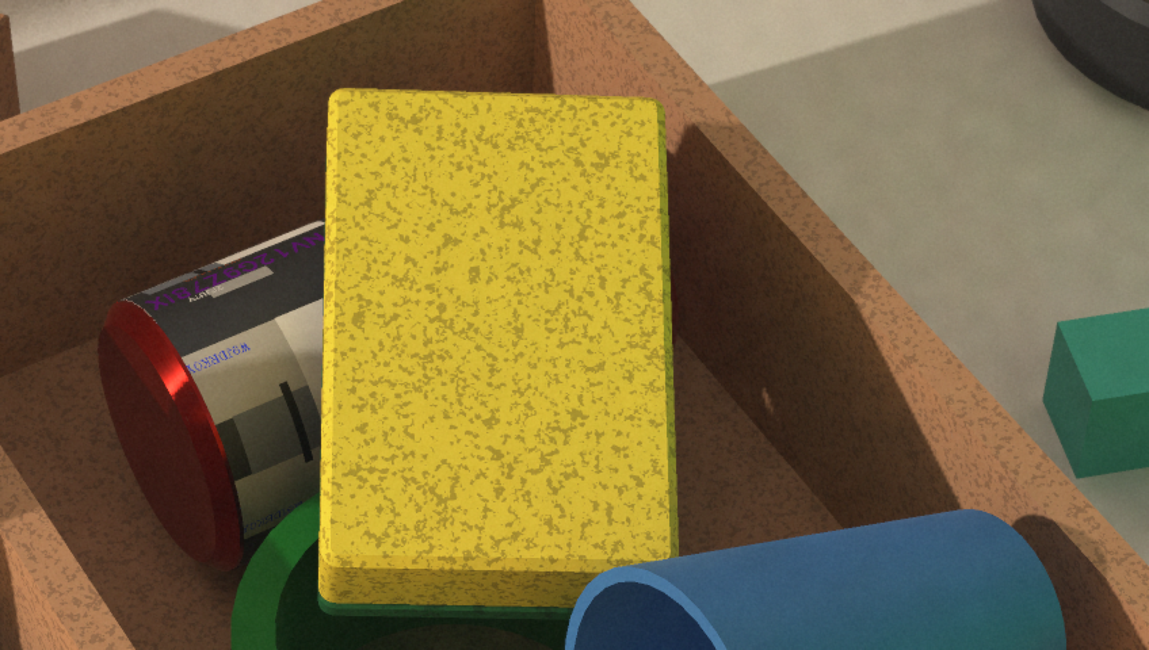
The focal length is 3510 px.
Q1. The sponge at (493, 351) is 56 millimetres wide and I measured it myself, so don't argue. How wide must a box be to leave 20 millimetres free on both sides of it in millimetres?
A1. 96 millimetres

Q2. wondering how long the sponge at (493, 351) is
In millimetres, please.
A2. About 88 millimetres

